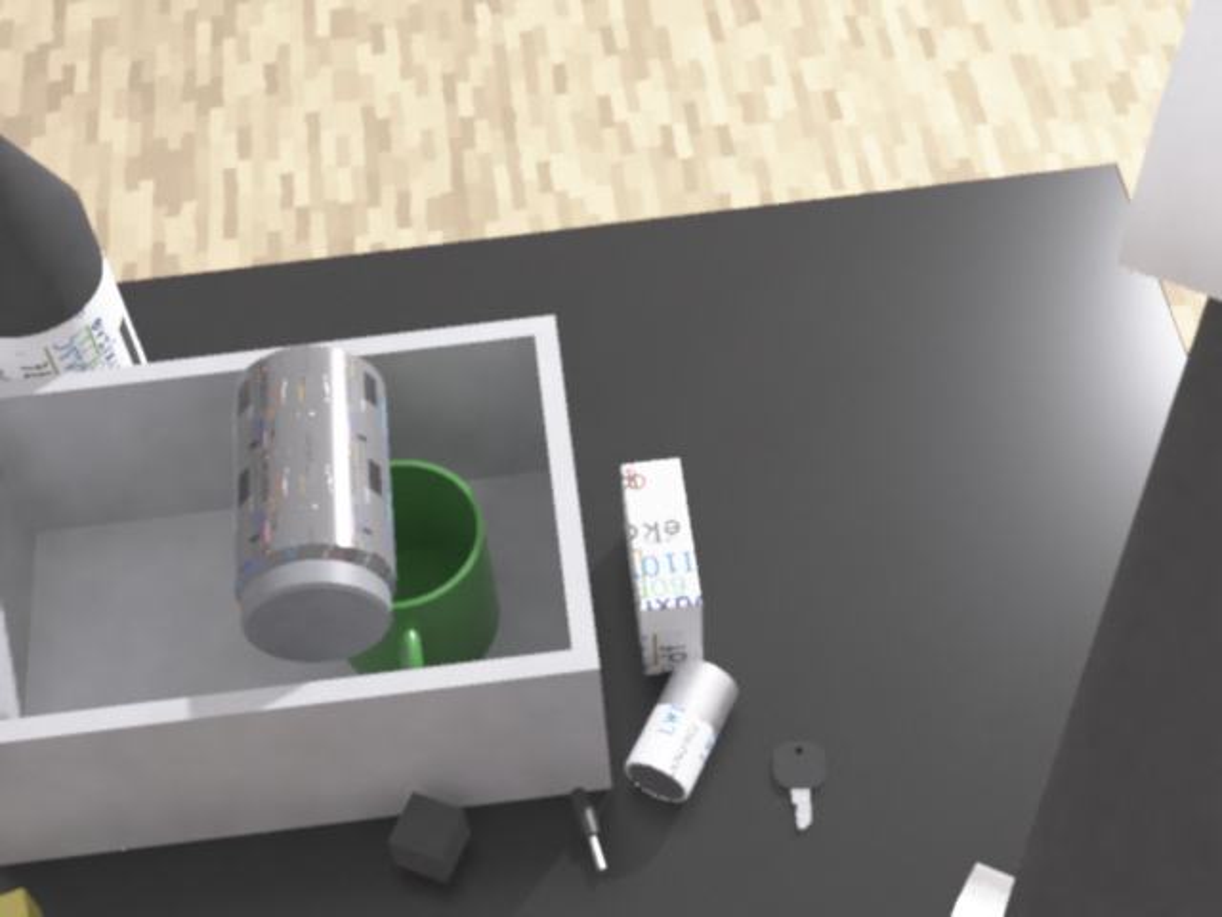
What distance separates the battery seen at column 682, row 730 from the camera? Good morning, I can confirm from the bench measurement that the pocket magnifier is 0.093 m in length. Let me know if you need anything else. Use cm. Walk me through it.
Real size ≈ 6.7 cm
Endpoints: (651, 791), (713, 666)
Size in pixels = √((713 − 651)² + (791 − 666)²) = 140 px
Focal length ≈ 1920 px
Distance = focal length × real size / size in pixels = 1920 × 6.7 / 140 = 91.9 cm
